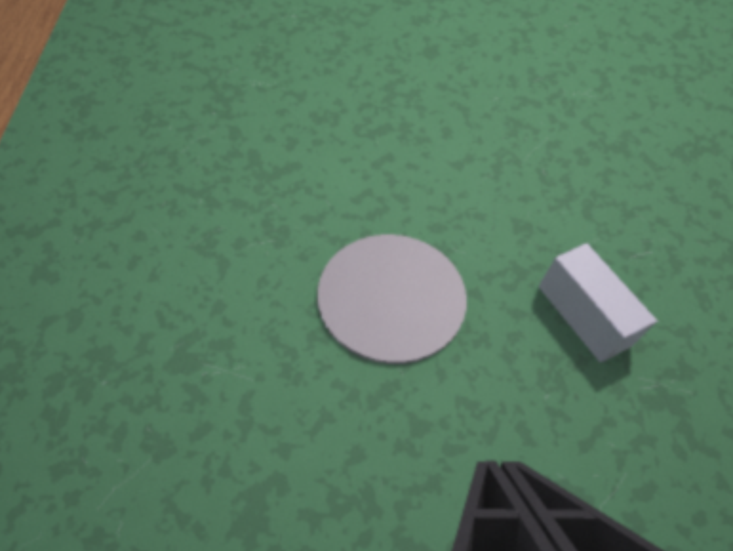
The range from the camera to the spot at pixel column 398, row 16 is 52.4 cm.
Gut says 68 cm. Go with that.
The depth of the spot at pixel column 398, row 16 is 52.4 cm.
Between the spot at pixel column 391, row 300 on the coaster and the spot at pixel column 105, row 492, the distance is 19.4 cm.
